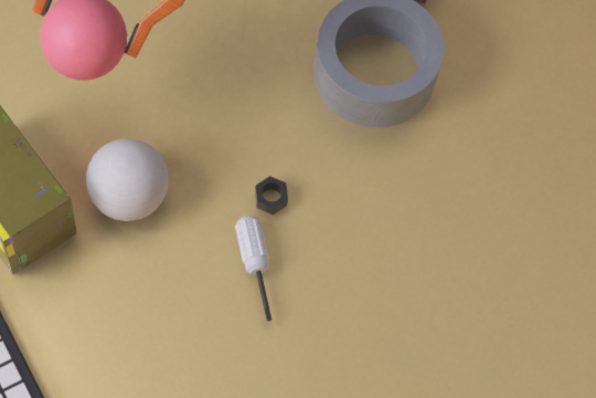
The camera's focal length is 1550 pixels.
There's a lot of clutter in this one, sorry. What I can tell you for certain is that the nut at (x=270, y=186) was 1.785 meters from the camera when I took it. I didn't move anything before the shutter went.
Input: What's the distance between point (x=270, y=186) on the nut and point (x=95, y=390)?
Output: Approximately 0.31 meters
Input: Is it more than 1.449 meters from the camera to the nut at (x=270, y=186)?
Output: Yes
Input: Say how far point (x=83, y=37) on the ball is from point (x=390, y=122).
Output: Approximately 0.409 meters
